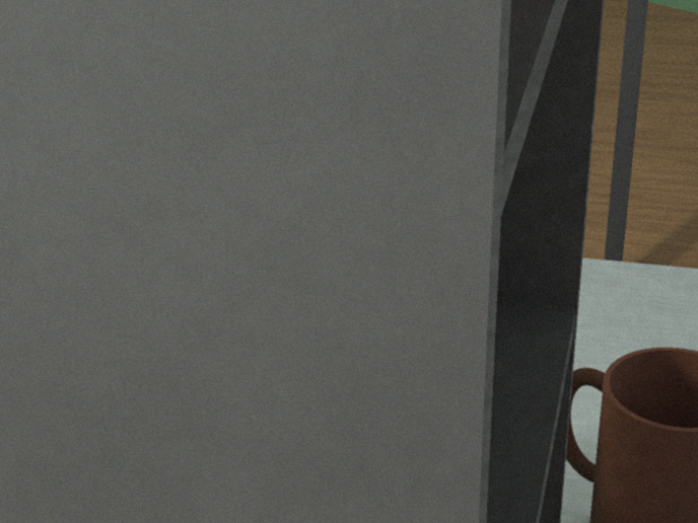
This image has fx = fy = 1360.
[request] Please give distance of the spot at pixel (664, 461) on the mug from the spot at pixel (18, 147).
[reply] 50 centimeters
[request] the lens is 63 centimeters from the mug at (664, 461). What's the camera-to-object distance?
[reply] 63 centimeters
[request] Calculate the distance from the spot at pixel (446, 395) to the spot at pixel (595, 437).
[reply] 57 centimeters
